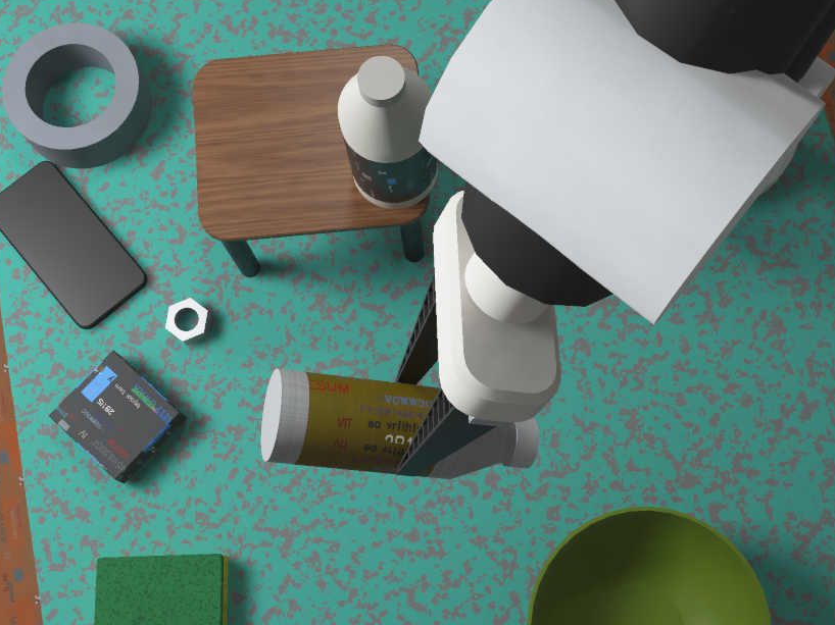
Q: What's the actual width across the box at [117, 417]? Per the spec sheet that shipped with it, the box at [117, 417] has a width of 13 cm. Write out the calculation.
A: Real size = 13.0 cm (given)
There's nothing to calculate: the width is 13.0 cm.
